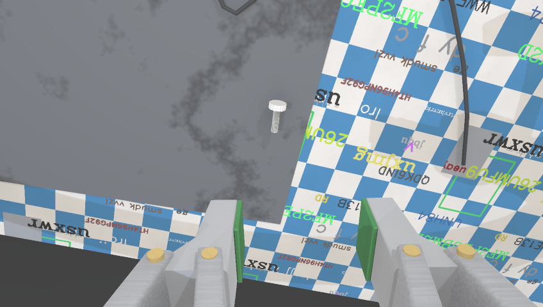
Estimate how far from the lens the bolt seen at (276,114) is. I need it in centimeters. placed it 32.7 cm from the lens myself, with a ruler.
32.7 cm.

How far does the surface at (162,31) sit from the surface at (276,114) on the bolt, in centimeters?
11.7 cm.

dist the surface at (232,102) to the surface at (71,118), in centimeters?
14.9 cm.

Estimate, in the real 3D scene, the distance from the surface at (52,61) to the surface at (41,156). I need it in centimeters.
9.7 cm.

